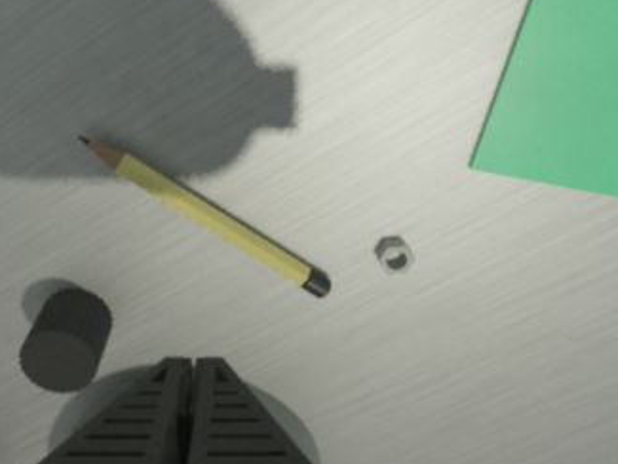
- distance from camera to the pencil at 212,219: 19.1 cm
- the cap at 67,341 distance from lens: 18.9 cm
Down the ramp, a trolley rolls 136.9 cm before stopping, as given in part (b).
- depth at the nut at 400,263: 20.7 cm
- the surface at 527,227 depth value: 20.6 cm
